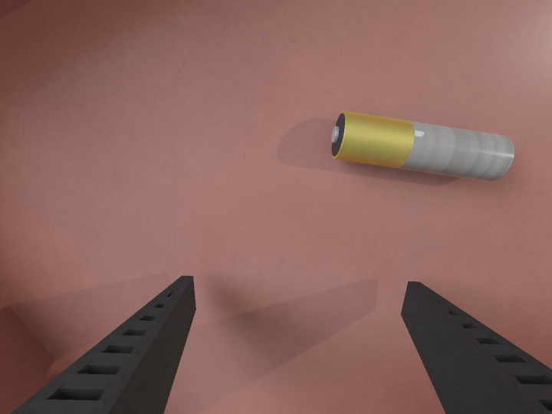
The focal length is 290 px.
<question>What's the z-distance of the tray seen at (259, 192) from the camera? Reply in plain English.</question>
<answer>It's 3.9 in away.</answer>
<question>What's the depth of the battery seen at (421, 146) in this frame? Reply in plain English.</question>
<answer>I'd say 3.2 in.</answer>
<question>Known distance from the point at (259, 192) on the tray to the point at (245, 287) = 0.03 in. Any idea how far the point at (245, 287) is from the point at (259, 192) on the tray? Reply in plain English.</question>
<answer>Roughly 1.5 in. The 0.03 in figure must have the wrong number or unit.</answer>
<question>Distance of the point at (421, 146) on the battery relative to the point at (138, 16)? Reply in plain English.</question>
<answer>That's roughly 3.5 in.</answer>
